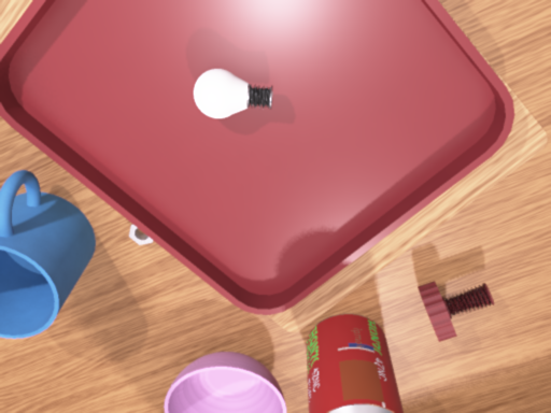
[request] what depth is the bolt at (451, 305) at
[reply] 17 inches
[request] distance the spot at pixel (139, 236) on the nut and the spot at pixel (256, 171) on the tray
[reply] 4.5 inches
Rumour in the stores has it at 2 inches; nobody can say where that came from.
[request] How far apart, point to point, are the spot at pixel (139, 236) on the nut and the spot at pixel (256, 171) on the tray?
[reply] 4.5 inches
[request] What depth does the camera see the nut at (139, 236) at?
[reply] 17 inches
